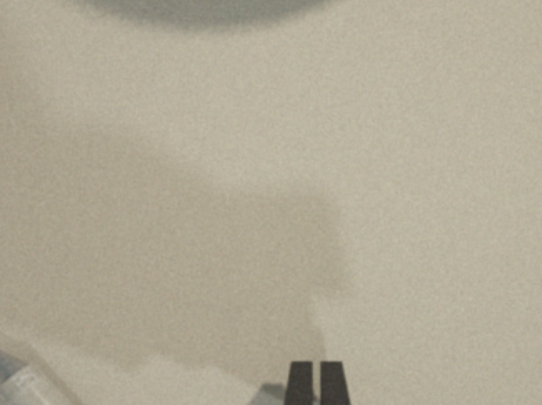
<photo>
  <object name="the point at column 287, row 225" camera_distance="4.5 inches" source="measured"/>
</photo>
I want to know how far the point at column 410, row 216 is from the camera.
About 4.4 inches.

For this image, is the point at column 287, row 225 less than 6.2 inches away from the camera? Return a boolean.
True

